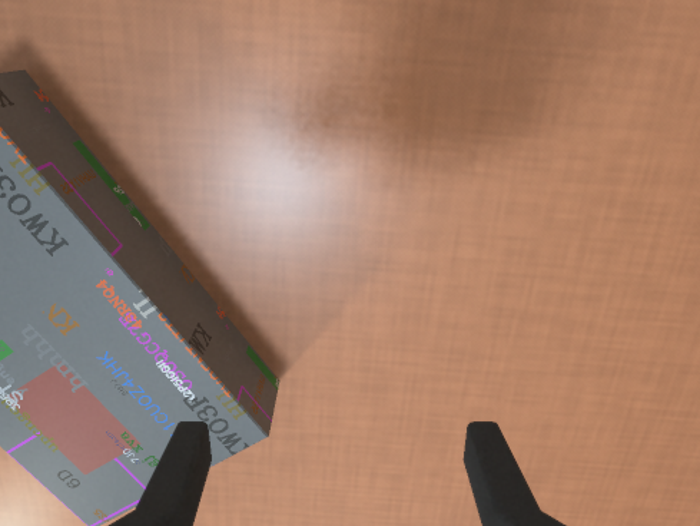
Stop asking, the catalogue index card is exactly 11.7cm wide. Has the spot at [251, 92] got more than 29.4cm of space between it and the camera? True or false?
false

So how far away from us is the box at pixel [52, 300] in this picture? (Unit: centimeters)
approx. 24.1cm

